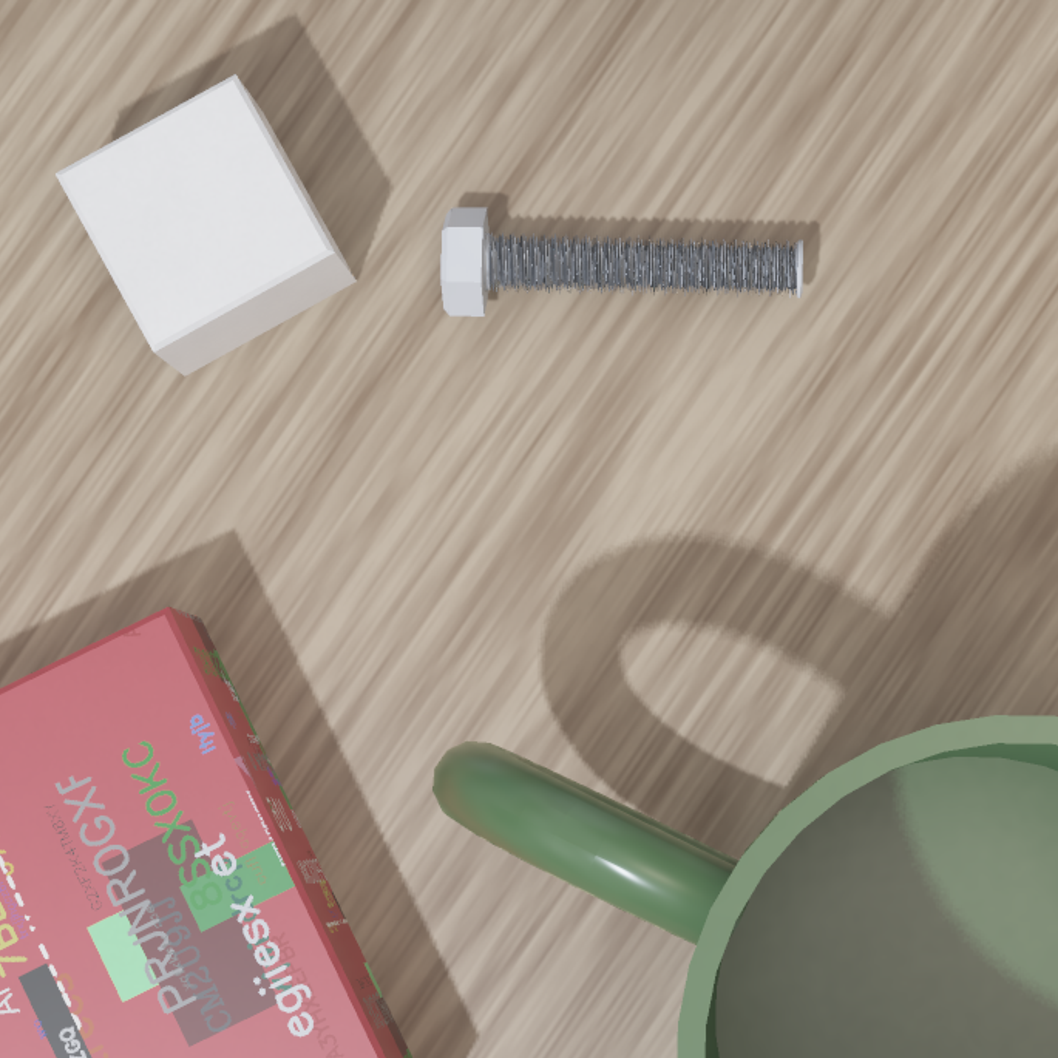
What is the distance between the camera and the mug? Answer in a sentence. The camera sees the mug at a depth of 475 mm.
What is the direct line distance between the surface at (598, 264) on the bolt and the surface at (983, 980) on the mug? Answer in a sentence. In the real scene, the surface at (598, 264) on the bolt and the surface at (983, 980) on the mug are separated by 106 mm, point to point.
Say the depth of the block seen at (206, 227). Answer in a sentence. The depth at the block seen at (206, 227) is 459 mm.
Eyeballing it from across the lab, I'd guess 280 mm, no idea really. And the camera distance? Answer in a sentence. In camera coordinates, the block seen at (206, 227) has a depth of 459 mm.
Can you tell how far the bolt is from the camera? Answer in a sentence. The bolt has a depth from the camera of 475 mm.
